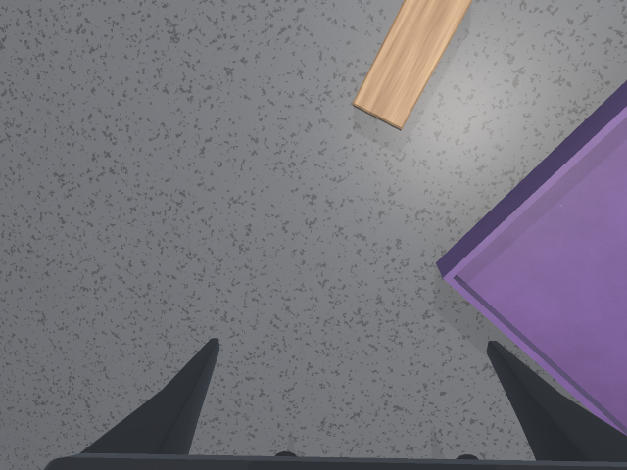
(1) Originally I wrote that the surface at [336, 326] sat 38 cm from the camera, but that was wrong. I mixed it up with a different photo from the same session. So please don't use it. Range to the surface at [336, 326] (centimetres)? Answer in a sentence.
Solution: The z-distance from the camera to the surface at [336, 326] is 27.4 cm.
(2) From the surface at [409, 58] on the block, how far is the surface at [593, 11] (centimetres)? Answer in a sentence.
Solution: Going straight from the surface at [409, 58] on the block to the surface at [593, 11] covers 10 cm.
